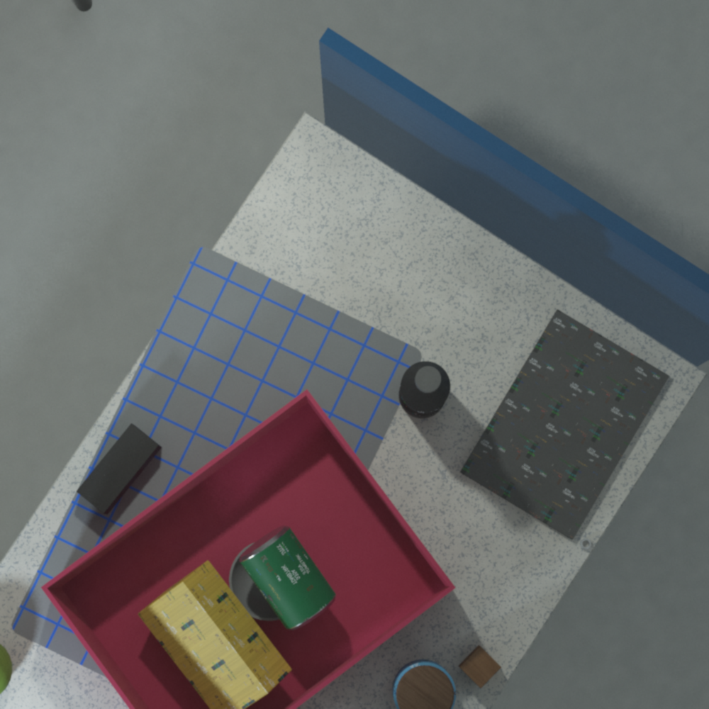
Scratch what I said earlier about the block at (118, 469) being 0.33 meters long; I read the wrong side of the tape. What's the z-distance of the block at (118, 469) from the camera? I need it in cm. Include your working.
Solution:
Actual size: about 10.8 cm
Opposite edges: (91, 503), (146, 435)
Size in the image = sqrt((146 - 91)^2 + (503 - 435)^2) = 87 px
Focal length: about 2100 px
Distance = focal length * actual size / size in the image = 2100 * 10.8 / 87 = 260.7 cm
